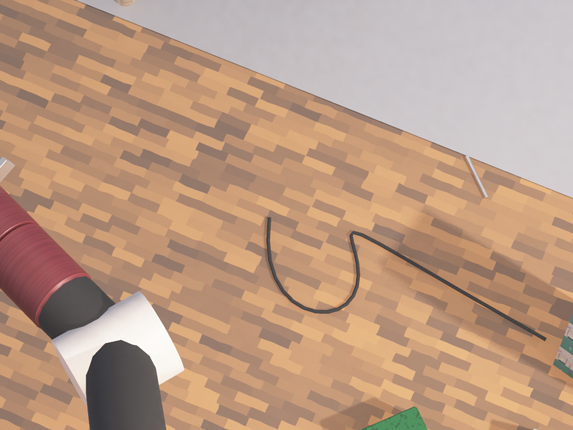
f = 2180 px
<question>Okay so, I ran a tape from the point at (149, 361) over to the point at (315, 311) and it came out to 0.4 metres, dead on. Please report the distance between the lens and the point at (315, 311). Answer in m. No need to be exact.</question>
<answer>2.3 metres</answer>
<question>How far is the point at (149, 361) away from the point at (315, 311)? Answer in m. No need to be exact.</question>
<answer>0.4 metres</answer>
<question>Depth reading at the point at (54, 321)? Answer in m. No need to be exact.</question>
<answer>2 metres</answer>
